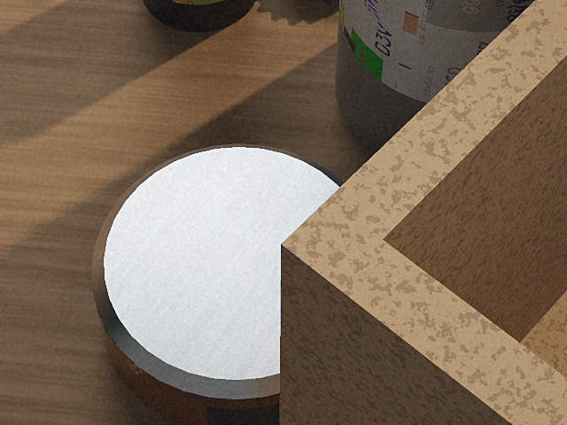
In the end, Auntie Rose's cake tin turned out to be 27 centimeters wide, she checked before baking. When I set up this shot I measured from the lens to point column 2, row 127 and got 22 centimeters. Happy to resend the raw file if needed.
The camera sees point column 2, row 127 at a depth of 22 centimeters.
